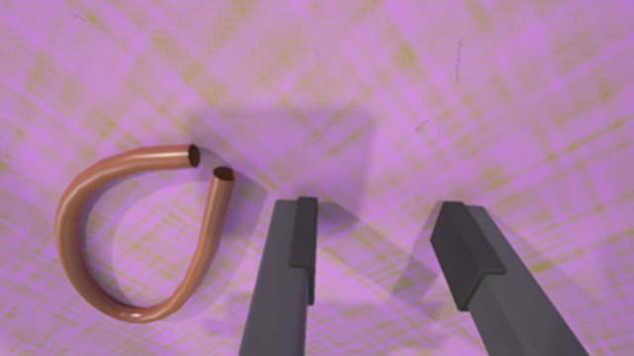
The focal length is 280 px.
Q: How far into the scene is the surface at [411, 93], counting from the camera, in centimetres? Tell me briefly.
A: Close to 6.6 cm.
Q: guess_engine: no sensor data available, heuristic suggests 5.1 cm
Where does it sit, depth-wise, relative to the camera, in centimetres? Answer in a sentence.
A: It's about 6.6 cm away.
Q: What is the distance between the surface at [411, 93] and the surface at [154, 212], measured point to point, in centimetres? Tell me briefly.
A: Looks like 8.8 cm.
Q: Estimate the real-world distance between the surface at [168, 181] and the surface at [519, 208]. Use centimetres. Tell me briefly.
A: 10.7 cm
